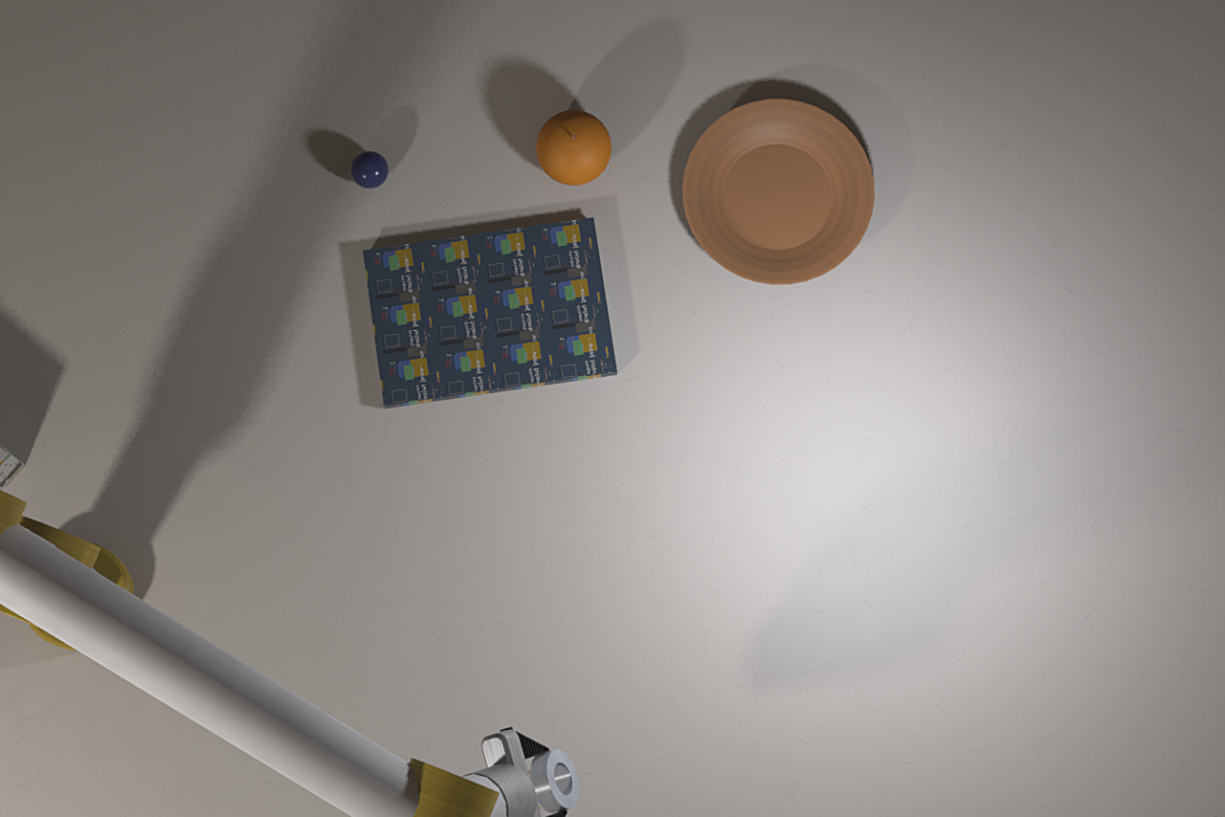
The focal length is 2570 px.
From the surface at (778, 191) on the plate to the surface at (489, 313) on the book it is 0.33 meters.
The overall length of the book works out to 0.24 meters.
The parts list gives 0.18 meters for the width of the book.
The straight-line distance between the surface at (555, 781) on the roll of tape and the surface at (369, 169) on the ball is 0.71 meters.
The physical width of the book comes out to 0.18 meters.
